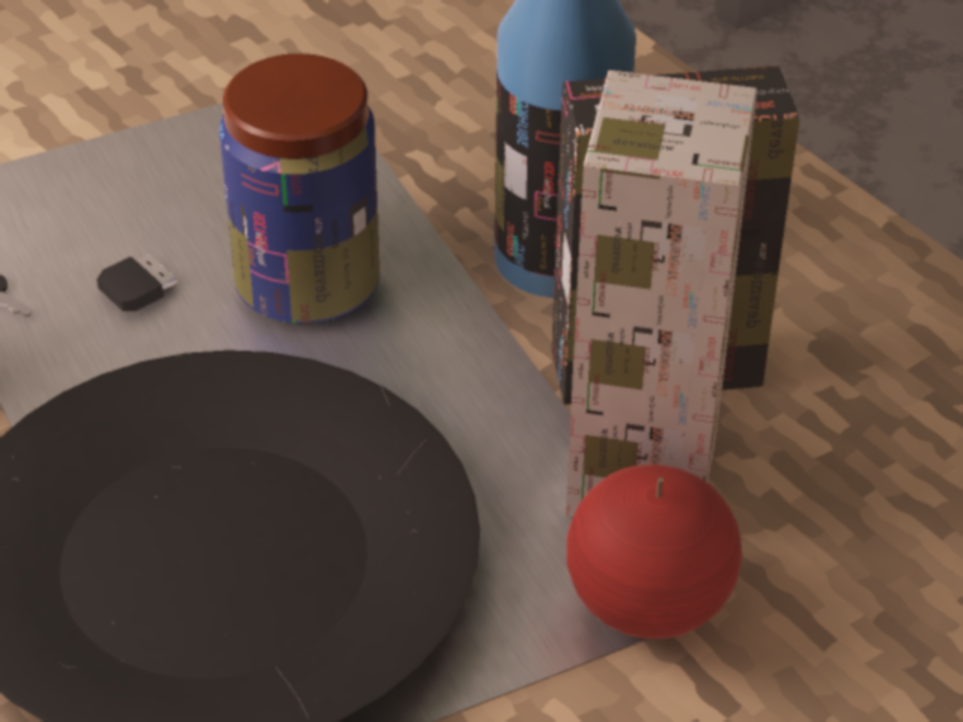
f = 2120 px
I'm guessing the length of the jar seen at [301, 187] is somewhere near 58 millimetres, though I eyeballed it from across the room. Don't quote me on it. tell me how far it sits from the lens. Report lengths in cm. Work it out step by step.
Physical span: about 13.7 cm
Edge pixels: (294, 53), (304, 322)
Apparent span = sqrt((304 - 294)^2 + (322 - 53)^2) = 269 px
Distance = focal length * physical span / apparent span = 2120 * 13.7 / 269 = 108.0 cm
